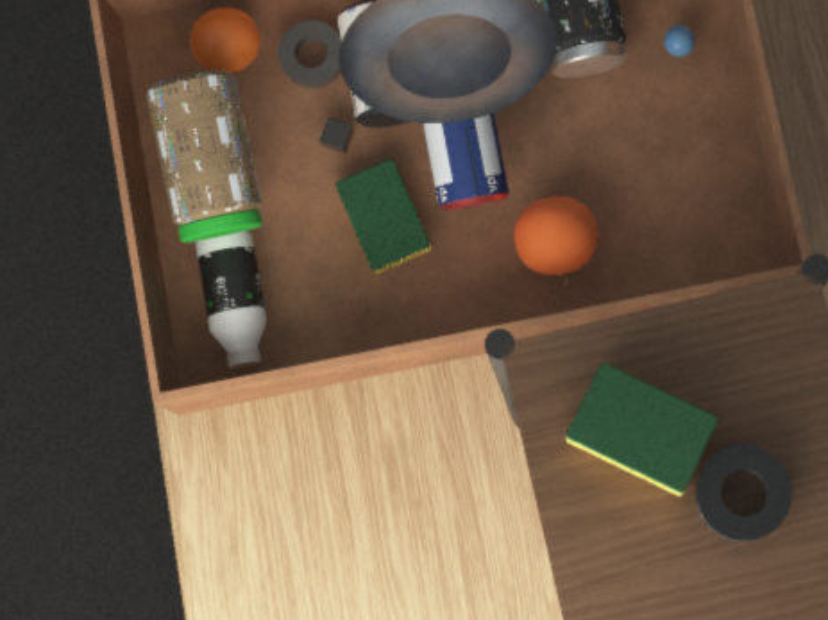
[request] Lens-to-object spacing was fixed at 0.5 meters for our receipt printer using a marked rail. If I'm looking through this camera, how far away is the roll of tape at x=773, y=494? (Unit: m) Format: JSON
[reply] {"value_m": 1.47}
